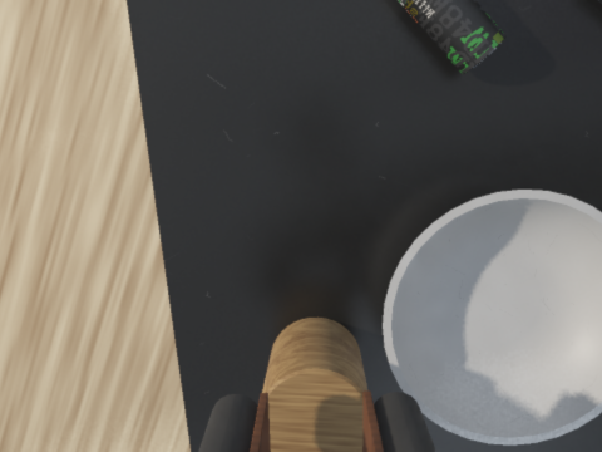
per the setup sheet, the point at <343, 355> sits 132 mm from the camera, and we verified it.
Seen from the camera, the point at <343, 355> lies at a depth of 132 mm.
